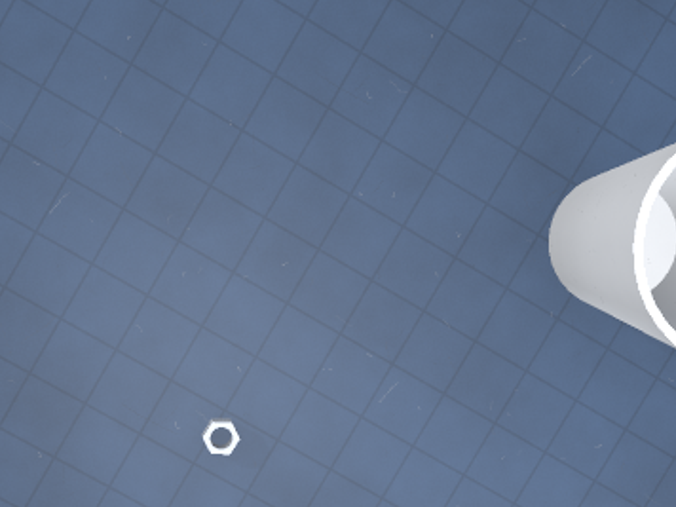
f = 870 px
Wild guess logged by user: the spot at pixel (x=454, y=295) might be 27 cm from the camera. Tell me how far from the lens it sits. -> 36 cm
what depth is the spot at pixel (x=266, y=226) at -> 34.5 cm
